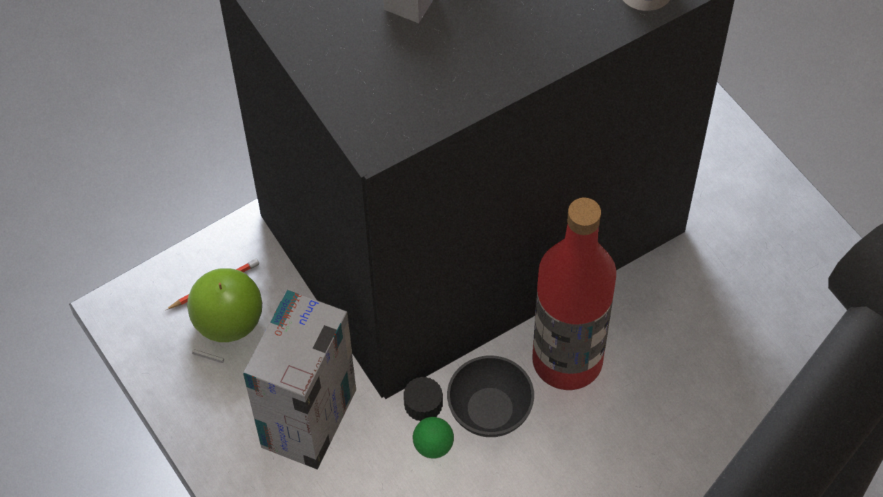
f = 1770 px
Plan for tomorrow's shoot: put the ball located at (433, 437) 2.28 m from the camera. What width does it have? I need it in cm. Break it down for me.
Distance from the camera ≈ 180.4 cm
Edges: (412, 437), (453, 437)
Size in pixels = 453 - 412 = 41 px
Physical size = distance from the camera × size in pixels / focal length = 180.4 × 41 / 1770 = 4.2 cm
